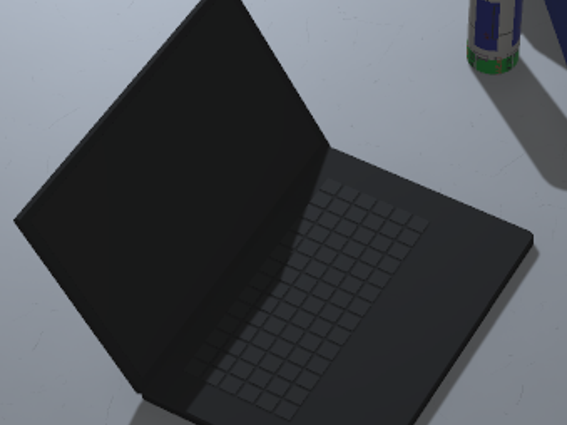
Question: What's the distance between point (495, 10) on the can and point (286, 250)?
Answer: 0.32 m

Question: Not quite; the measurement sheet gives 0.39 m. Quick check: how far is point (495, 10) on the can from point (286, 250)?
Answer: 0.39 m

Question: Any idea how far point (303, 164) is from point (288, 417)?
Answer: 0.35 m

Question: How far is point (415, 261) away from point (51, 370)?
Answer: 0.43 m

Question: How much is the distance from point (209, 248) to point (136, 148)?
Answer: 0.16 m

